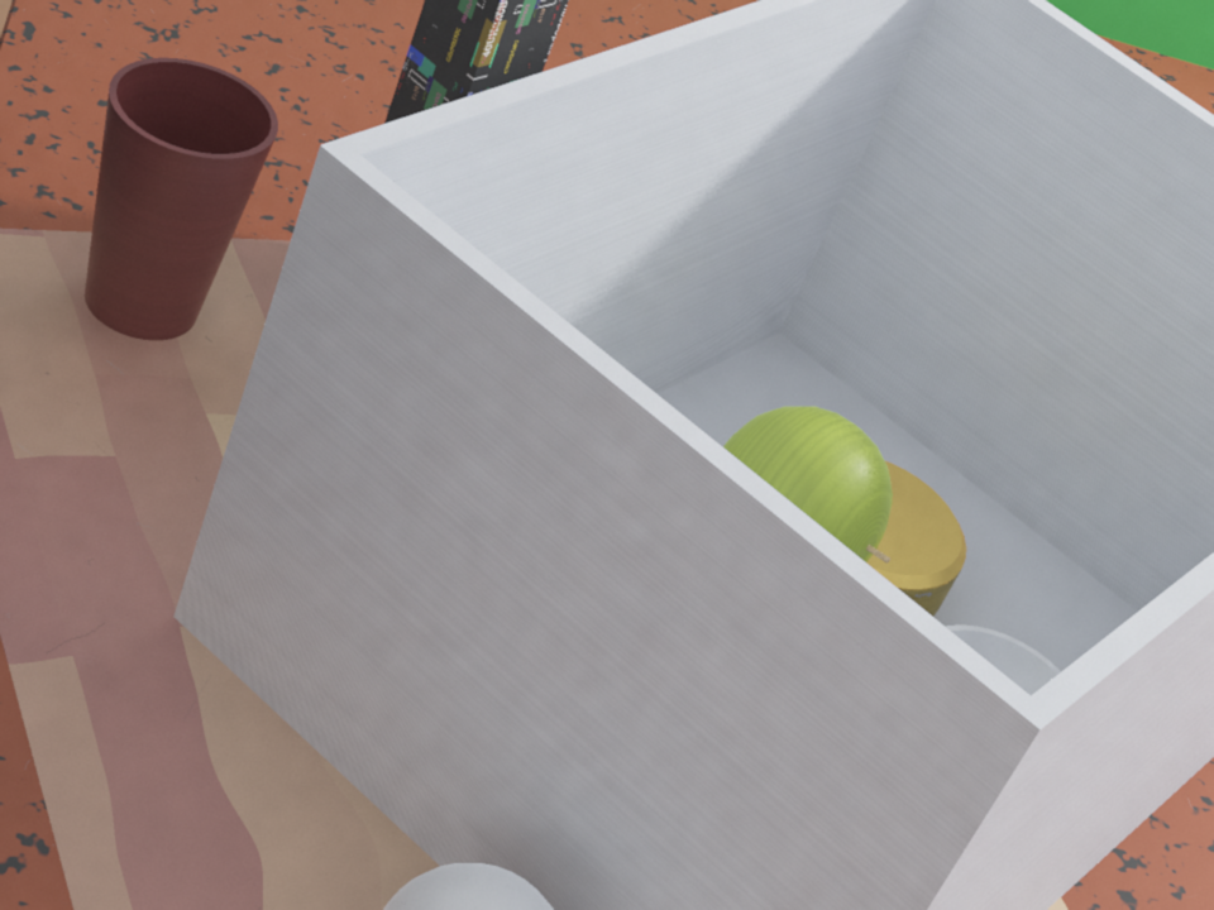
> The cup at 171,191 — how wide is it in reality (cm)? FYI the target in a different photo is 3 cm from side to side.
Approx. 6 cm.
